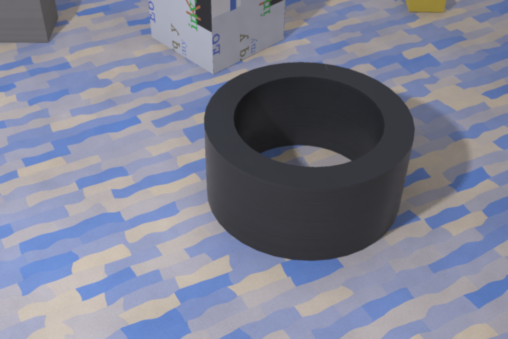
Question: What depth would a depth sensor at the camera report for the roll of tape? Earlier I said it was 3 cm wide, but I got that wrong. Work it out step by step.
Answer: Physical size ≈ 10.0 cm
Edges: (204, 140), (405, 180)
Apparent size = √((405 − 204)² + (180 − 140)²) = 205 px
Focal length ≈ 690 px
Distance = focal length × physical size / apparent size = 690 × 10.0 / 205 = 33.7 cm
